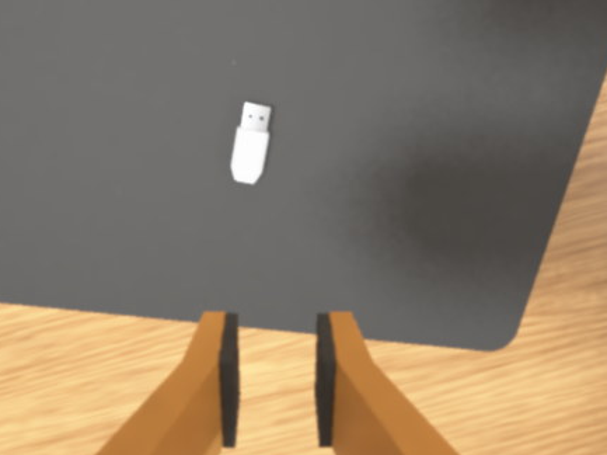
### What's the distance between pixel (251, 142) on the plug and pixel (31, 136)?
~106mm.

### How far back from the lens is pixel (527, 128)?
~281mm.

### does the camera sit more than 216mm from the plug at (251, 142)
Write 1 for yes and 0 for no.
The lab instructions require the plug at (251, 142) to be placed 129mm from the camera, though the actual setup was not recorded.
1.

